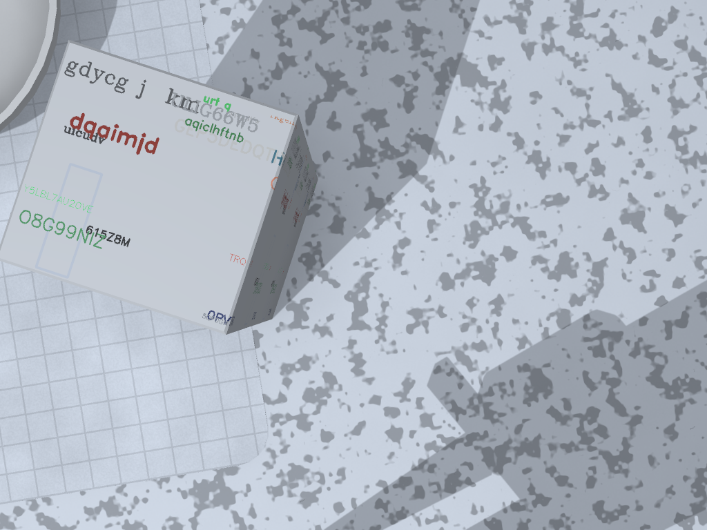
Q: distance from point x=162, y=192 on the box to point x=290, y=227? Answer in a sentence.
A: A straight line from point x=162, y=192 on the box to point x=290, y=227 would be 11.5 cm long.
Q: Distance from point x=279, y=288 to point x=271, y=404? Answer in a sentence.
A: A string stretched from point x=271, y=404 to point x=279, y=288 would measure 5.7 cm.
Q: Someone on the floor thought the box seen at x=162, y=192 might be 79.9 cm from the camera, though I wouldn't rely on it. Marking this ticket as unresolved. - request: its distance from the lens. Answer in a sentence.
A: The distance between the lens and the box seen at x=162, y=192 is 31.6 cm.
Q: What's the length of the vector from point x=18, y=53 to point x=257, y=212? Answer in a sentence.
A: As the crow flies, point x=18, y=53 to point x=257, y=212 is 23 cm.
